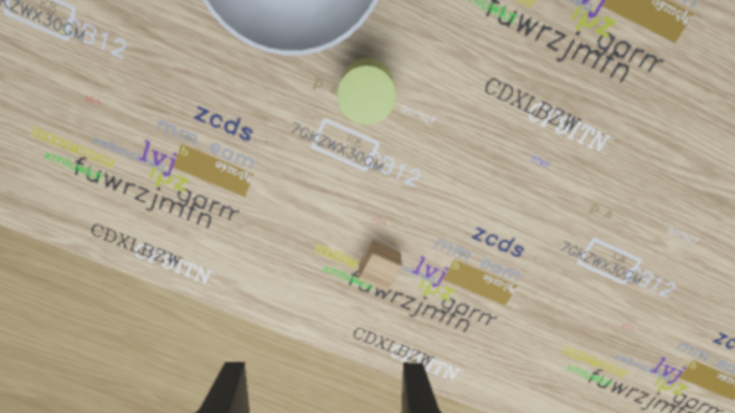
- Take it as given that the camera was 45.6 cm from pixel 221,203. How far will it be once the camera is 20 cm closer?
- 25.6 cm.
